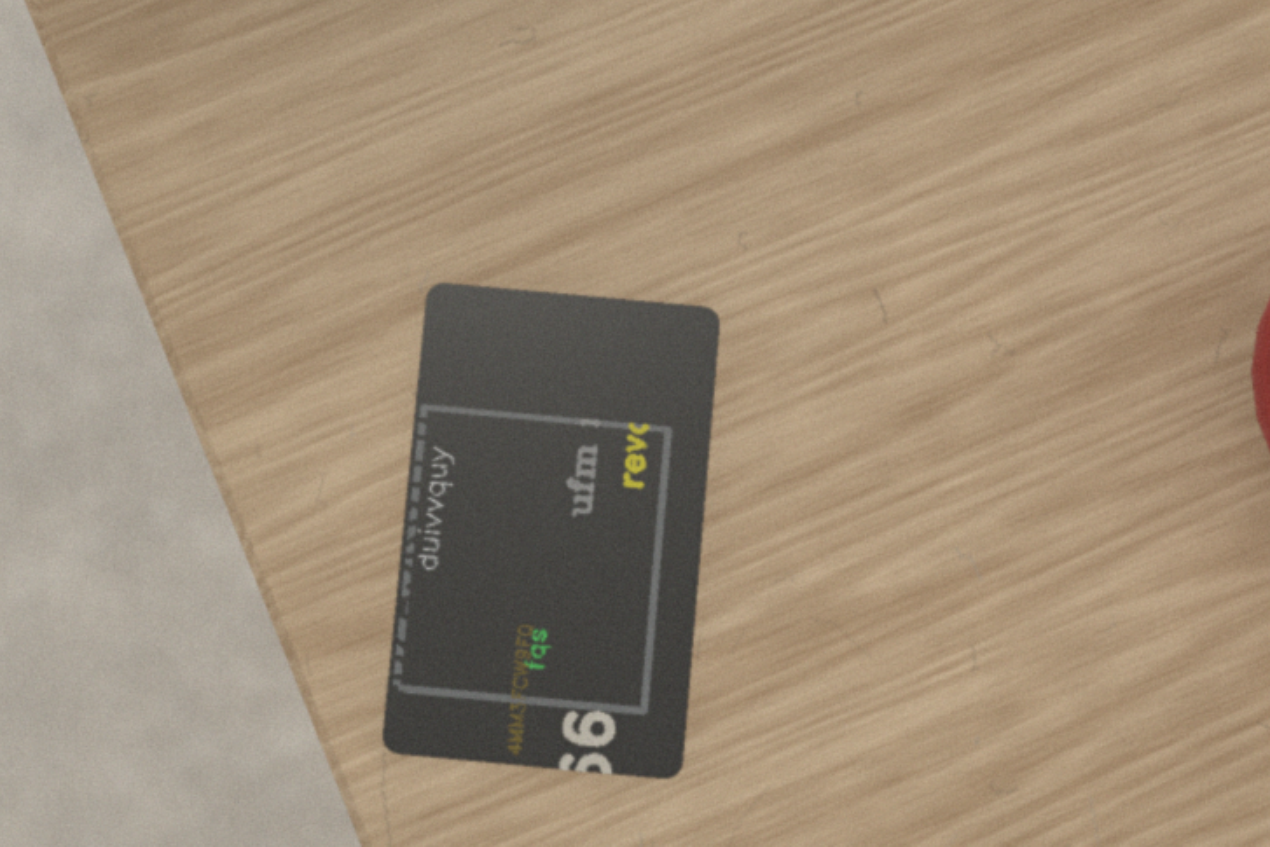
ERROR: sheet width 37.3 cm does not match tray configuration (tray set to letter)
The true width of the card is 5.4 cm.
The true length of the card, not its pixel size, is 8.5 cm.
